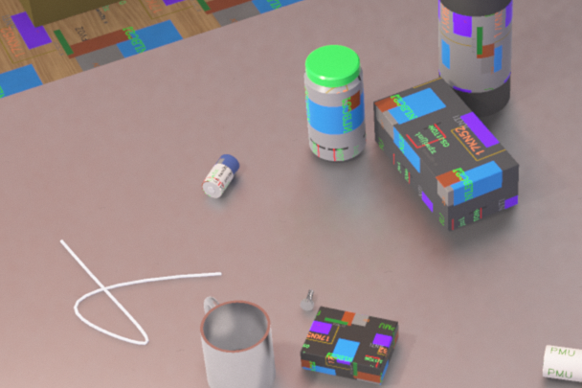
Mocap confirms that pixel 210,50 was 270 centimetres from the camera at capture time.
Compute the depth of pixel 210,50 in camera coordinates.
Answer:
270 centimetres
